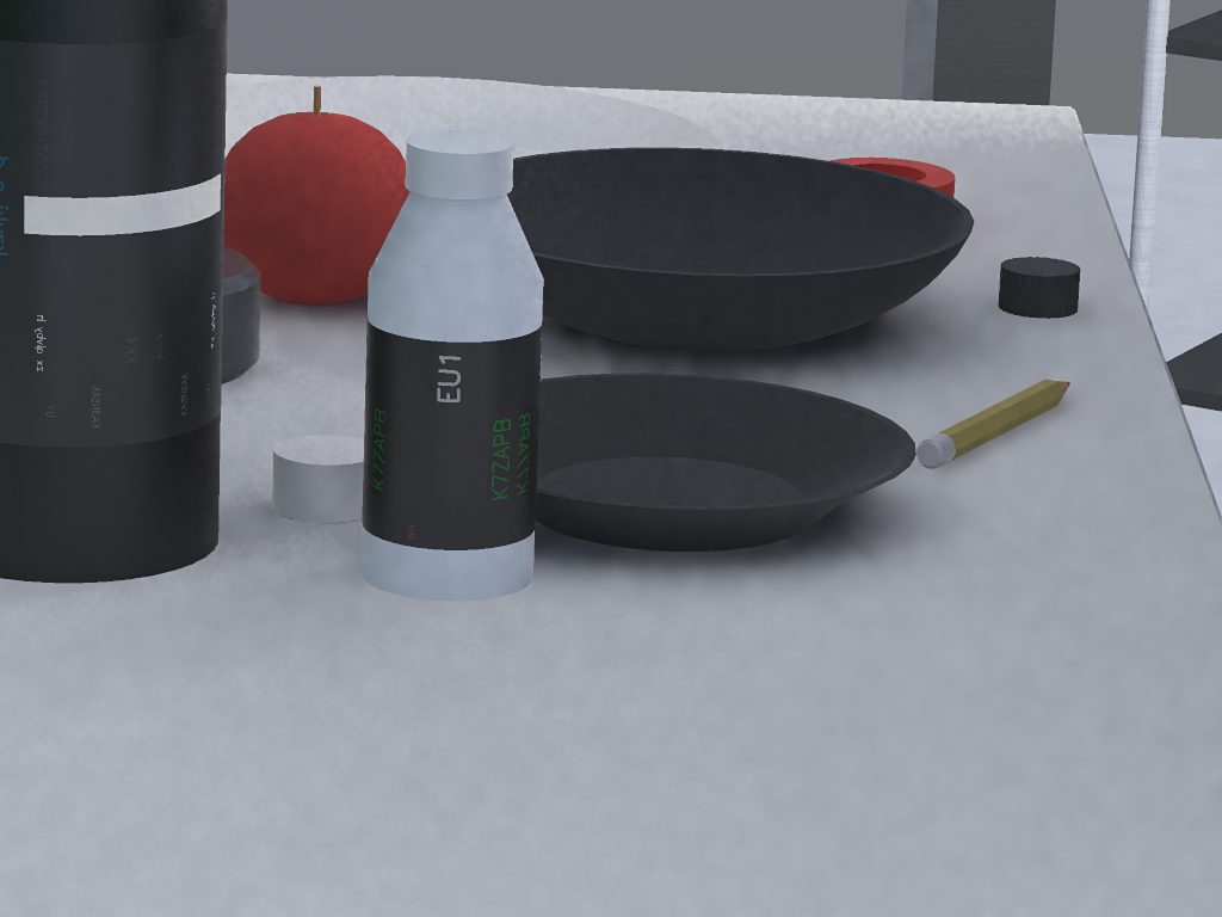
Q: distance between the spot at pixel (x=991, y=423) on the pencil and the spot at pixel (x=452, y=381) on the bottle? 0.25 m
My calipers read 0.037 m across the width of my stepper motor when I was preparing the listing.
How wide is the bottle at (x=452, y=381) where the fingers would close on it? 0.05 m
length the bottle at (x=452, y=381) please 0.13 m
